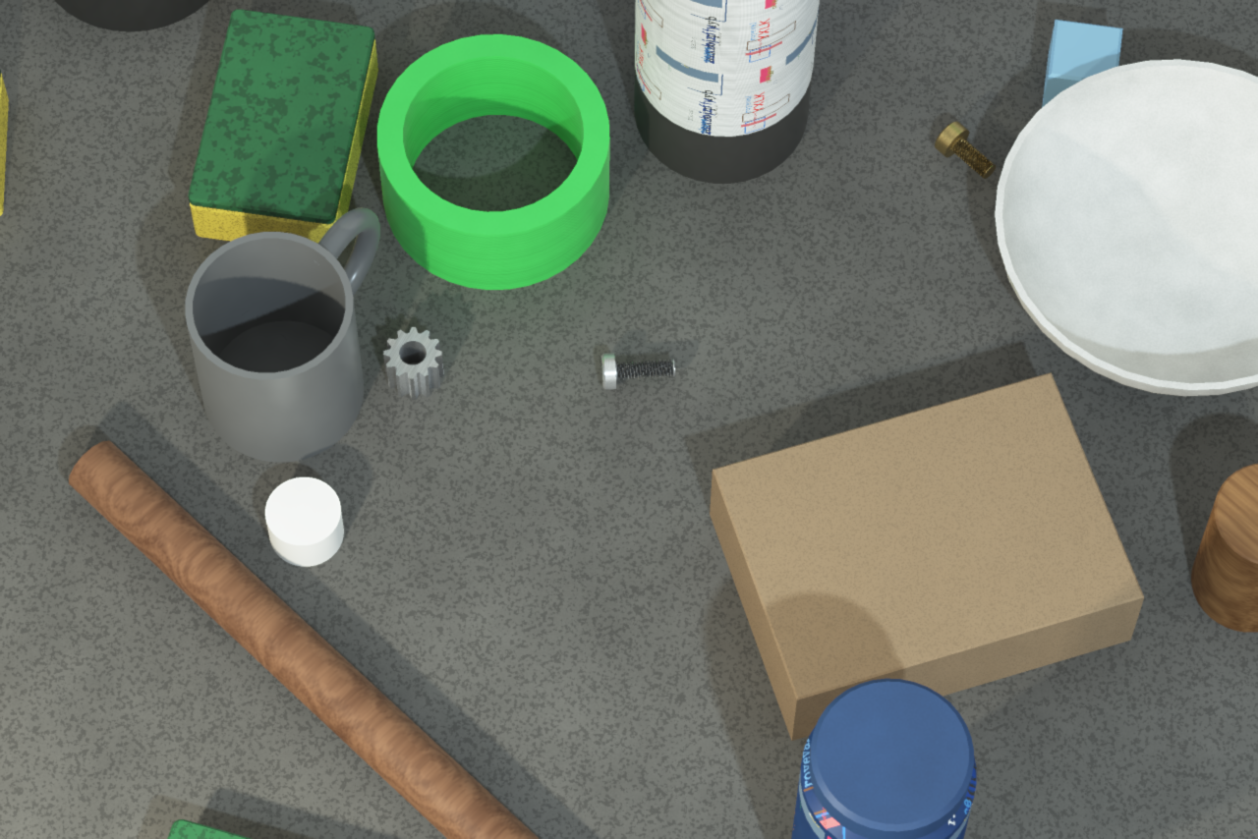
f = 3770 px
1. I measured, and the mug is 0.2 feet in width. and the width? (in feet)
0.2
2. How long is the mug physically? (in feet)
0.3
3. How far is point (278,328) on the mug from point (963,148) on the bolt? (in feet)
0.9
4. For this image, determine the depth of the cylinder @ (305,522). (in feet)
4.4
